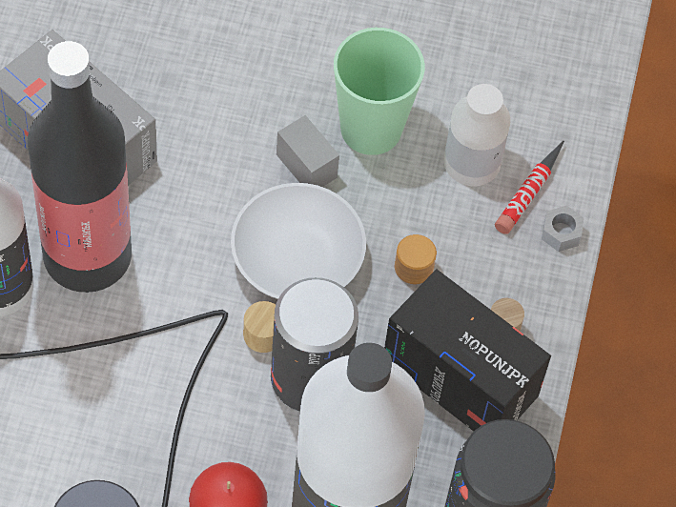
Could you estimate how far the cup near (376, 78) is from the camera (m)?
2 m
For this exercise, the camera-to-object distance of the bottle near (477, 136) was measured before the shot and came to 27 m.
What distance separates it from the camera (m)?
Roughly 1.9 m. The 27 m figure must have the wrong number or unit.
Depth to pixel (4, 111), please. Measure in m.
1.9 m
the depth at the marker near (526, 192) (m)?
1.9 m
